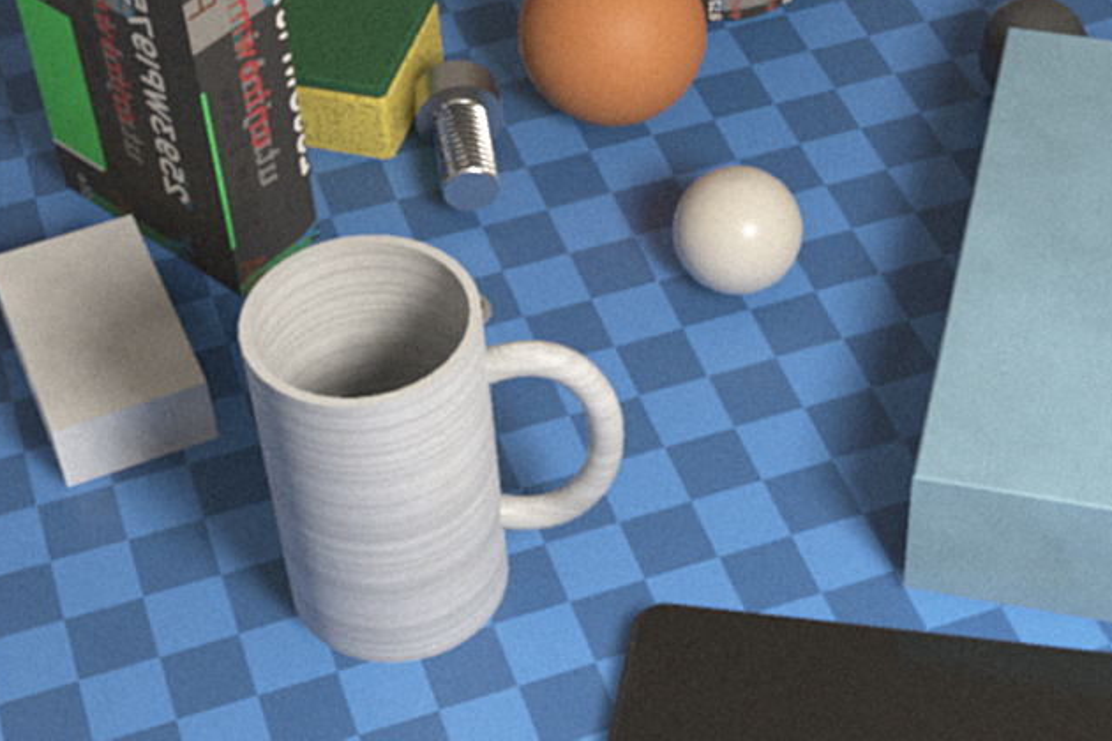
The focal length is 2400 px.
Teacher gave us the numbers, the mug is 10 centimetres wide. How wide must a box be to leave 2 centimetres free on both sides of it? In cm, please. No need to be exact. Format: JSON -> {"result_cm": 14}
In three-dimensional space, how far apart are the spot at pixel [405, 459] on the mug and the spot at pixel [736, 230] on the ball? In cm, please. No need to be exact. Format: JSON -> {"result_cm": 18}
